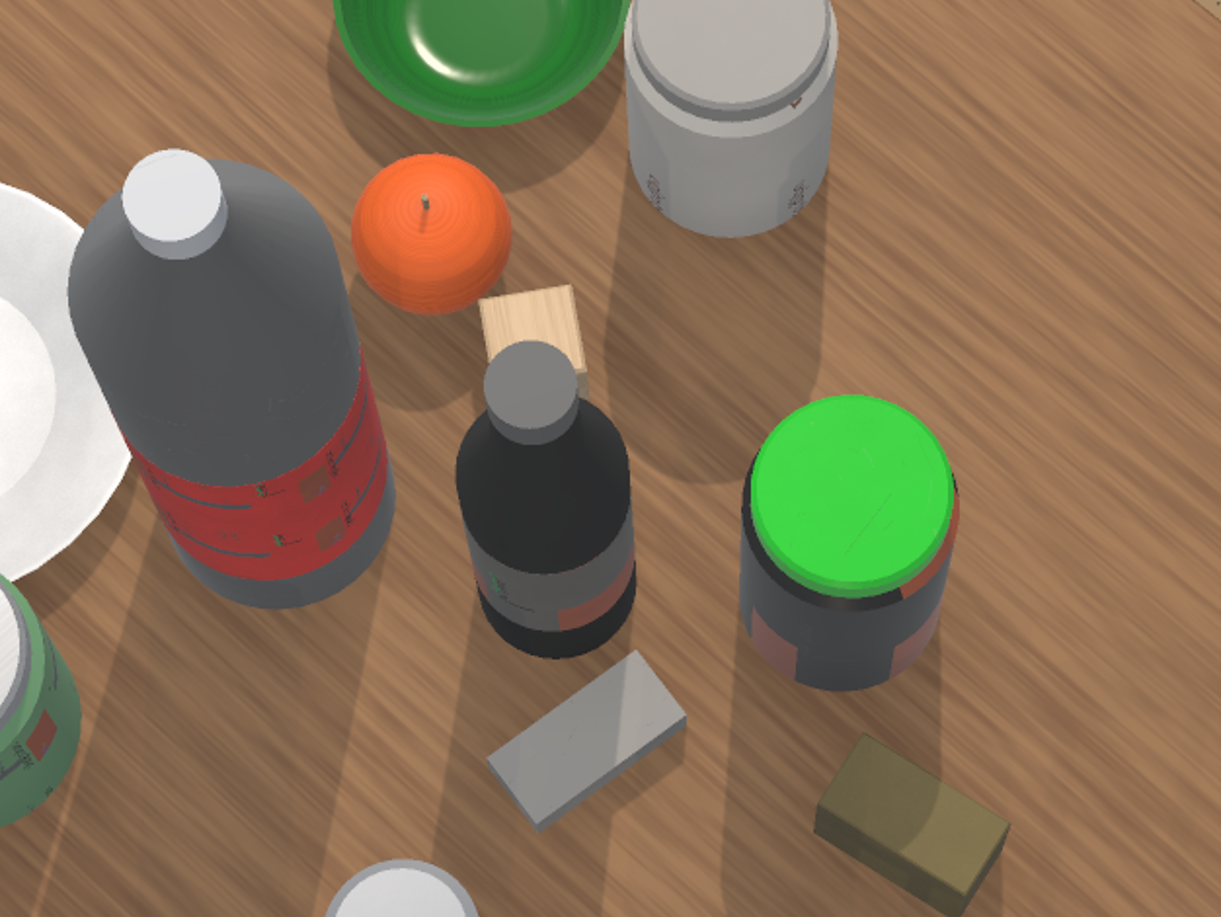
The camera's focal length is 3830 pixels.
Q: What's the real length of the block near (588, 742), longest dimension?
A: 0.2 ft end to end.
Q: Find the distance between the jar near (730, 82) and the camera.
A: That's 4.5 ft.
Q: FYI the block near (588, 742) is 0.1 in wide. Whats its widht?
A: It looks closer to 0.1 ft, so I'd double-check that 0.1 in.
